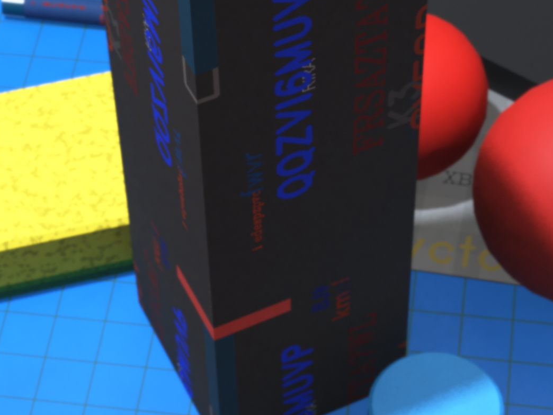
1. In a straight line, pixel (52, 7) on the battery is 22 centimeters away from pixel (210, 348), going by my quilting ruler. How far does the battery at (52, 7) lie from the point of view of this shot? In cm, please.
75.9 cm.
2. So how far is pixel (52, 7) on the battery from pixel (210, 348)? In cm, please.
22 cm.
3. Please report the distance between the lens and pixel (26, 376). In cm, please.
65.7 cm.
